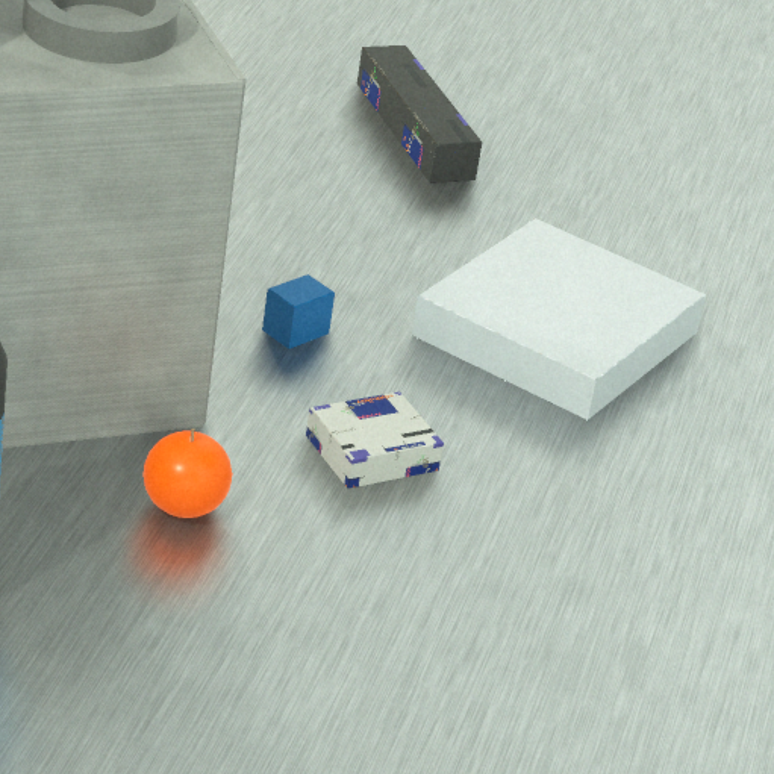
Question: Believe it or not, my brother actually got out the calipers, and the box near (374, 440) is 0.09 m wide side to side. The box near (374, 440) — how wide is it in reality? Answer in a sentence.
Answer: The physical width of the box near (374, 440) comes out to 0.09 m.

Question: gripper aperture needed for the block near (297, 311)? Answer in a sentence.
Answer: The width of the block near (297, 311) is 0.06 m.

